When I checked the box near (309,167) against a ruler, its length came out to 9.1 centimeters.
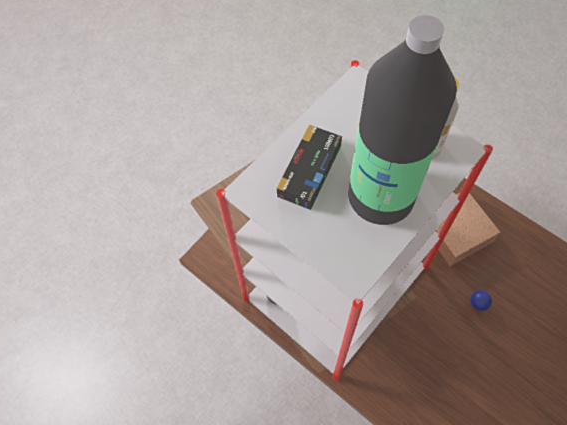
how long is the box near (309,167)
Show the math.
Actual size ~ 9.1 cm (given)
Answer: 9.1 cm
